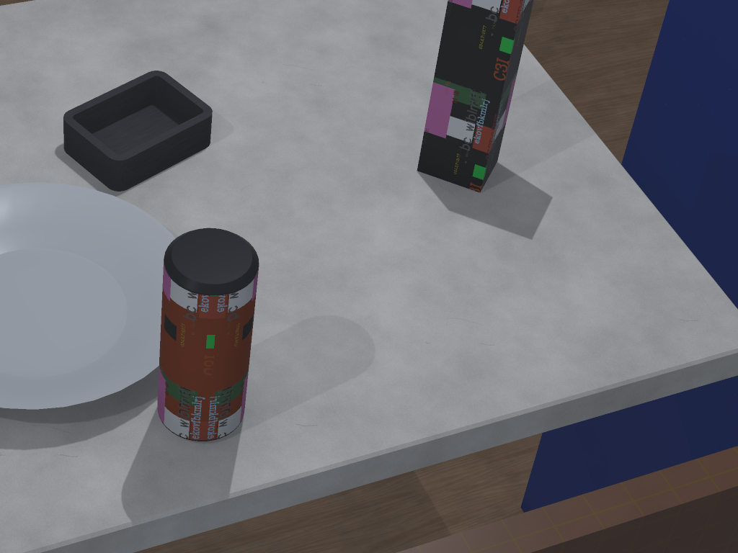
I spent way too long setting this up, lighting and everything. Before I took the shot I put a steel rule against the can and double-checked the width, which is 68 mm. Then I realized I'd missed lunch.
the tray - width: 129 mm
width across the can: 68 mm
